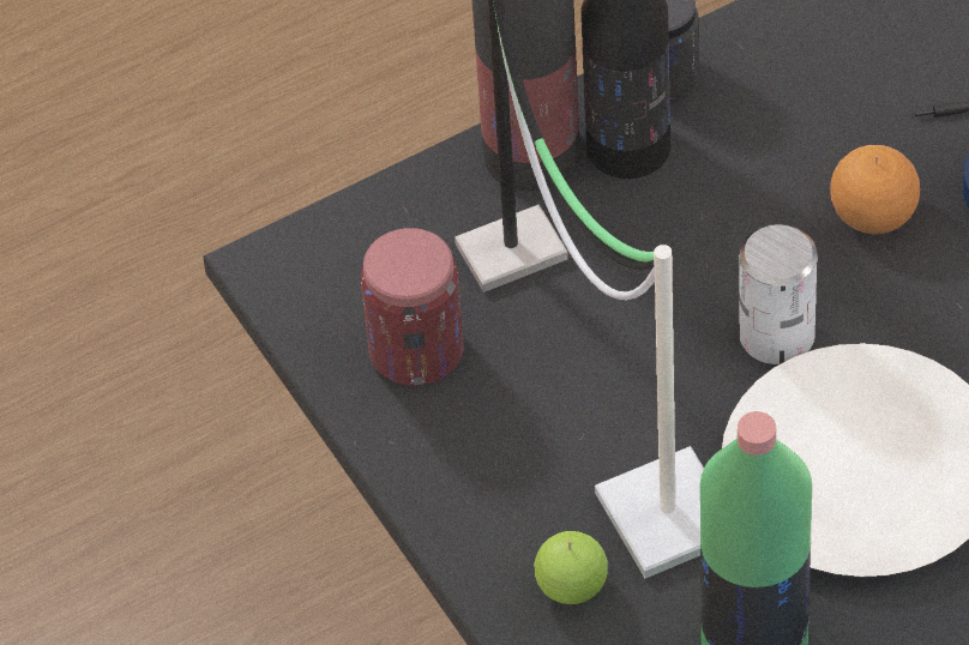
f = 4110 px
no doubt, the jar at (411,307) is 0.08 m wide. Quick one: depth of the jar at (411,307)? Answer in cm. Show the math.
Real size ≈ 8.0 cm (as stated)
Edges: (364, 311), (460, 302)
Apparent size = √((460 - 364)² + (311 - 302)²) = 96 px
Depth = focal length · real size / apparent size = 4110 · 8.0 / 96 = 342.5 cm
